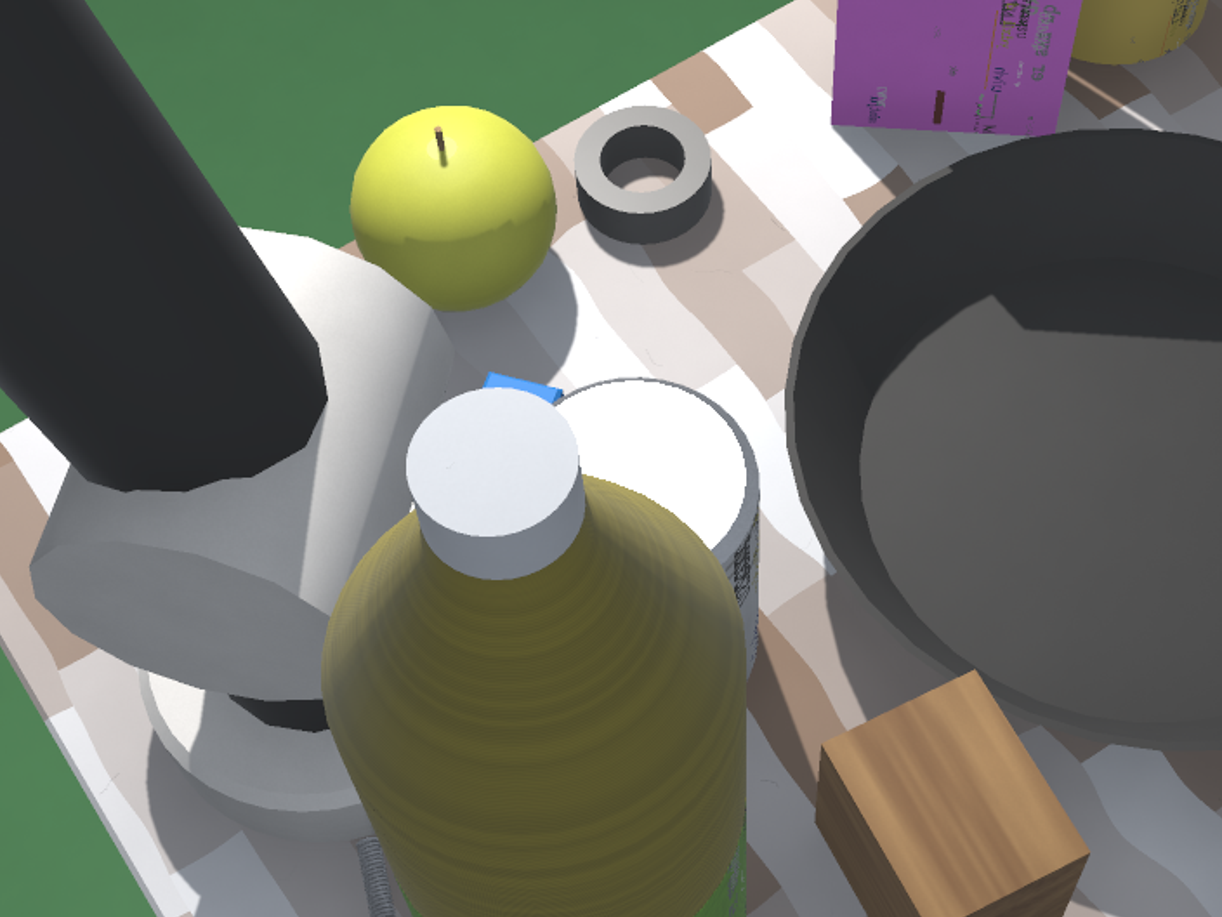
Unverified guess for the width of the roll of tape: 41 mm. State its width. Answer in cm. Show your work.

Depth ≈ 74.9 cm
Edges: (575, 175), (710, 175)
Span in the image = 710 - 575 = 135 px
Focal length ≈ 2010 px
Real span = depth * span in the image / focal length = 74.9 * 135 / 2010 = 5.0 cm
